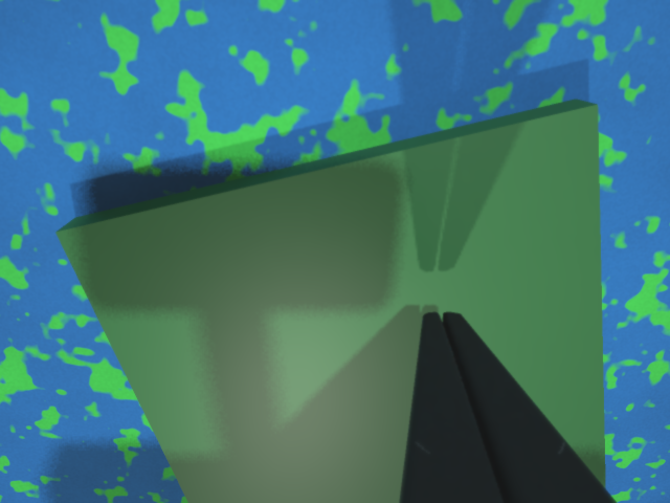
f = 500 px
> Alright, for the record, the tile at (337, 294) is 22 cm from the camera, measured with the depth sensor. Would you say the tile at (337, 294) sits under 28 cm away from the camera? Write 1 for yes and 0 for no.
1
